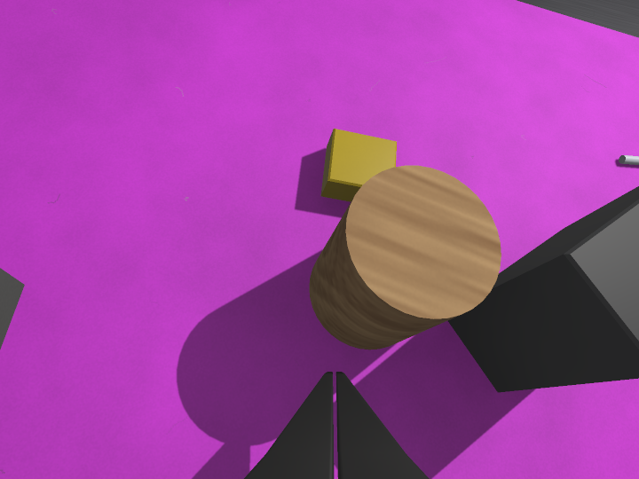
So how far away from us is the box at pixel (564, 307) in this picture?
4.7 in

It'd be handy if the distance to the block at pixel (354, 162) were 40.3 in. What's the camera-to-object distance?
6.8 in

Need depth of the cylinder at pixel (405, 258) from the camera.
4.6 in

